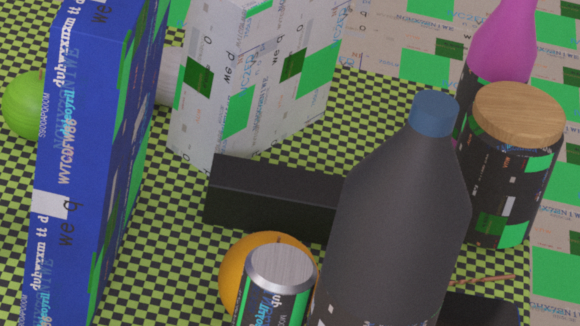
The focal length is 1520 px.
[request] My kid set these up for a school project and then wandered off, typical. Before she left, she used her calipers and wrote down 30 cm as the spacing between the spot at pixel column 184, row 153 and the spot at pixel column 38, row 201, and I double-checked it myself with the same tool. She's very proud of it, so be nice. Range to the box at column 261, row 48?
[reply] 129.3 cm
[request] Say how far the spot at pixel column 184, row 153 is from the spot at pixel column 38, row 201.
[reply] 30 cm
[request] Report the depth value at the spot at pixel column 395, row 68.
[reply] 271.1 cm
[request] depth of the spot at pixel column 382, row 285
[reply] 99.8 cm
